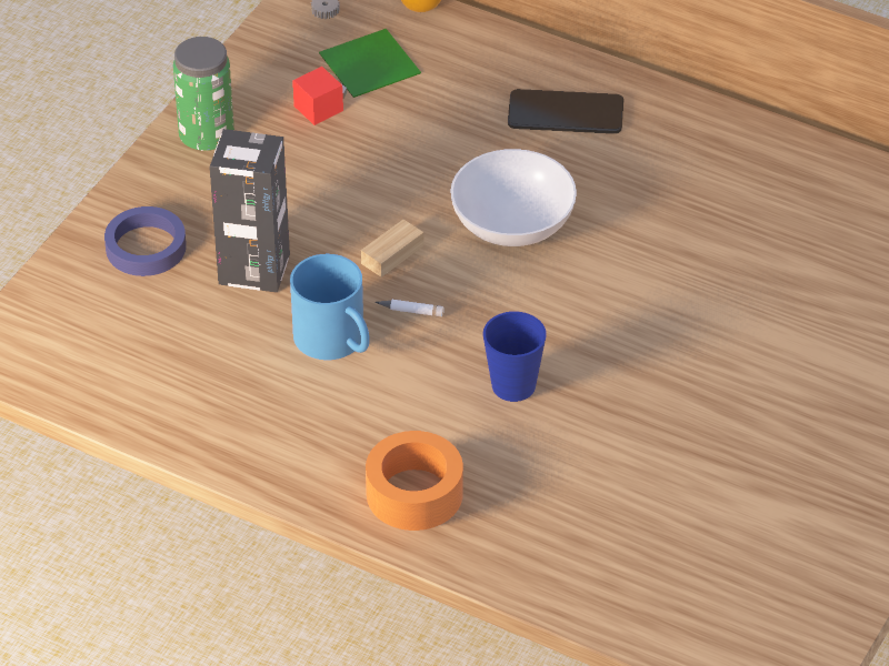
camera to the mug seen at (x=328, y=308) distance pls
Around 3.99 meters
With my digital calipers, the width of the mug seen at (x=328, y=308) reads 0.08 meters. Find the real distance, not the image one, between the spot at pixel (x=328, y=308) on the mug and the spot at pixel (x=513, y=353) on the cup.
Around 0.22 meters
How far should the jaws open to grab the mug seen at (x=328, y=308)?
0.08 meters
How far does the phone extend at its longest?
Around 0.14 meters
